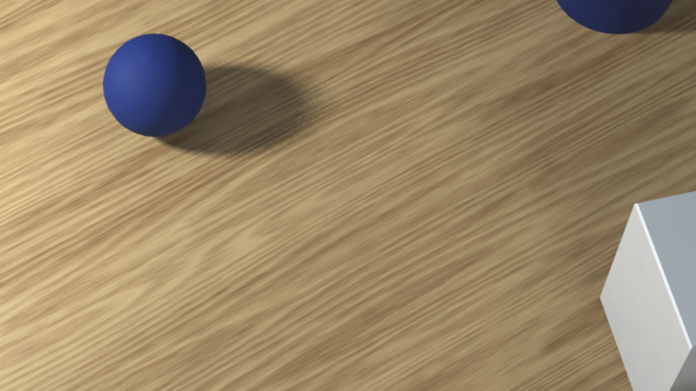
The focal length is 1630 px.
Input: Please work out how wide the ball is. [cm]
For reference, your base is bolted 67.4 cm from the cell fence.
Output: 4.2 cm
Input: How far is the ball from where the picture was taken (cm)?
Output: 65.2 cm
